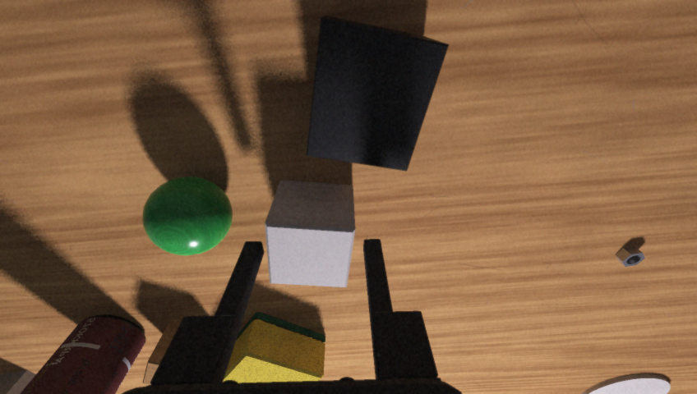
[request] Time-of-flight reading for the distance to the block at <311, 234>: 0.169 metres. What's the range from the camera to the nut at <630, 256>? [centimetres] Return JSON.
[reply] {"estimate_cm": 24.8}
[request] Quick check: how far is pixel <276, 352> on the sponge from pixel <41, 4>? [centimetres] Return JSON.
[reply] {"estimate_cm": 29.9}
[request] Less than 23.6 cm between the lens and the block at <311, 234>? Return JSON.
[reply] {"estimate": true}
